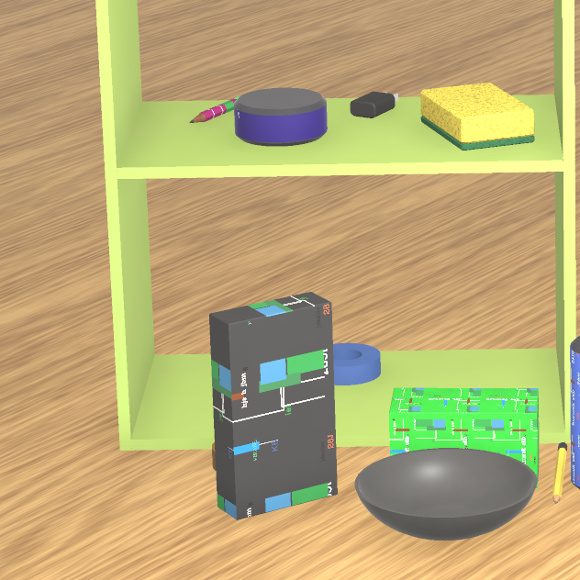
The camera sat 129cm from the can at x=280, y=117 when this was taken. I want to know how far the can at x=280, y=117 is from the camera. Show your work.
Depth: about 129.0 cm, as given
No estimate is needed, so the answer is 129.0 cm.
